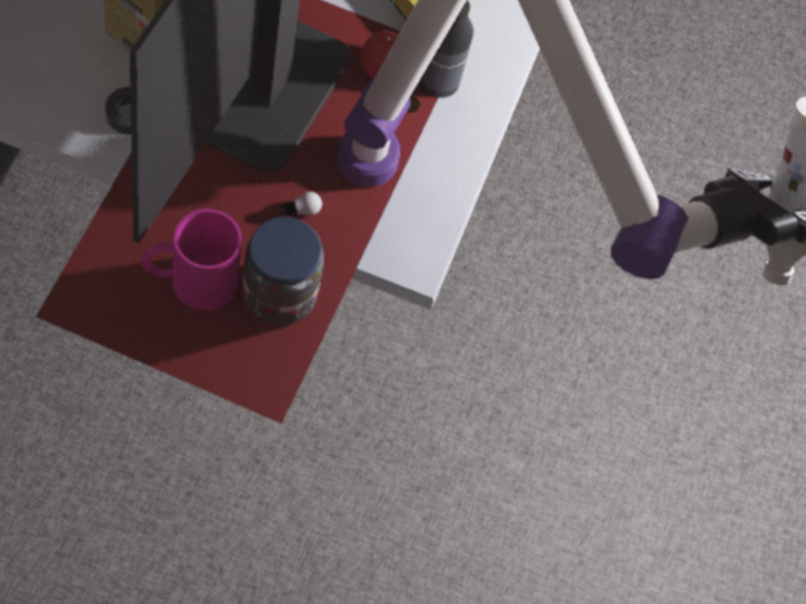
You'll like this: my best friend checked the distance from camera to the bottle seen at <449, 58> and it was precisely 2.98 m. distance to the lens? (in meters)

2.98

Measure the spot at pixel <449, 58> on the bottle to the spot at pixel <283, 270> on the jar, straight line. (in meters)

0.52

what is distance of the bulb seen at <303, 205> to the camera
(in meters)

2.92

